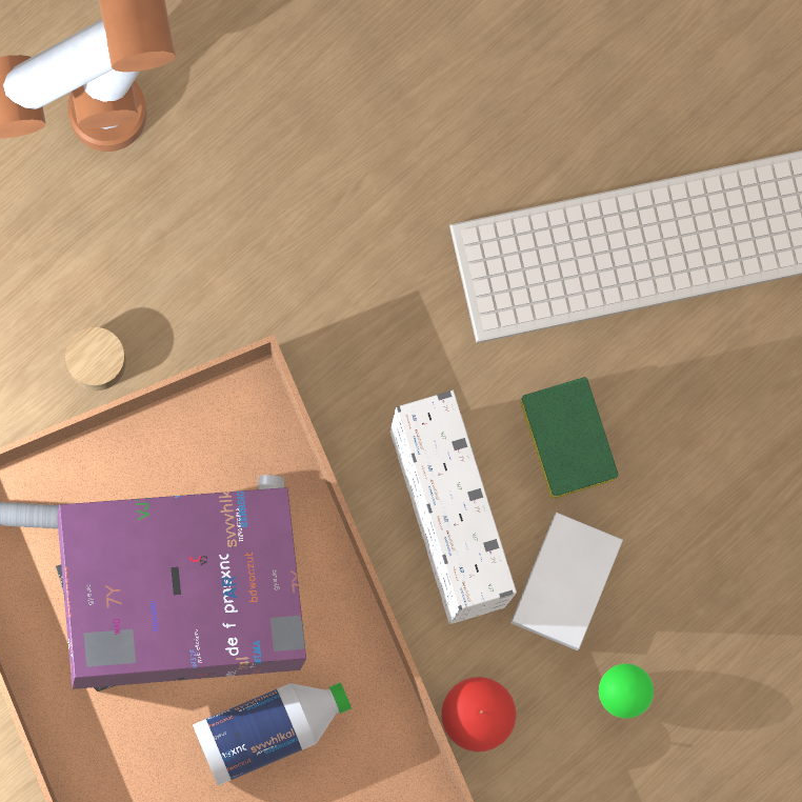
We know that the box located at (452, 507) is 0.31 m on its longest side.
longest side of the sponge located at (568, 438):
0.15 m
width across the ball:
0.08 m
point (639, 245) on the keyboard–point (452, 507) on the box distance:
0.55 m
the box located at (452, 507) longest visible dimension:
0.31 m
